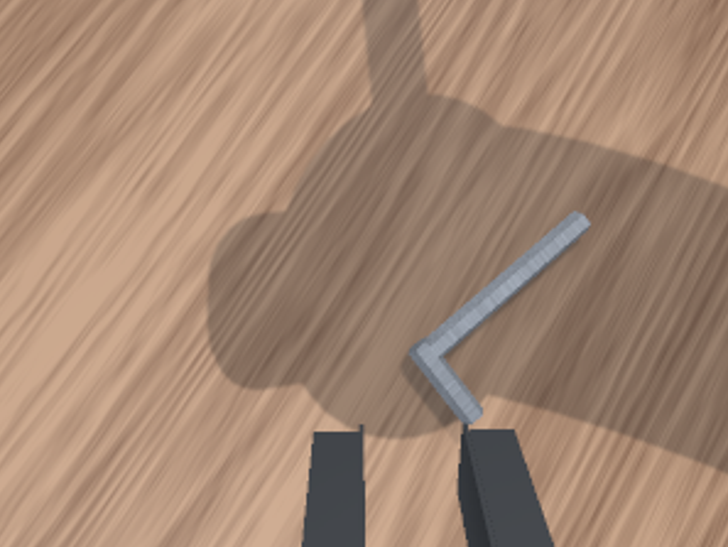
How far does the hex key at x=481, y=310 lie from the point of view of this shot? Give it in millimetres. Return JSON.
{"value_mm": 163}

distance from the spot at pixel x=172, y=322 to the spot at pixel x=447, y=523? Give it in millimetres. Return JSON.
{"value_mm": 97}

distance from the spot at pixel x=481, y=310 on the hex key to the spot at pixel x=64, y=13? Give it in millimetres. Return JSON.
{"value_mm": 146}

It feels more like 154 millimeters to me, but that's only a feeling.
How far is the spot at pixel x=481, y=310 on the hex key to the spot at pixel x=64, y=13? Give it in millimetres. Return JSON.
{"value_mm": 146}

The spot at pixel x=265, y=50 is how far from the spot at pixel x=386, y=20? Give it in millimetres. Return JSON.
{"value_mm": 39}

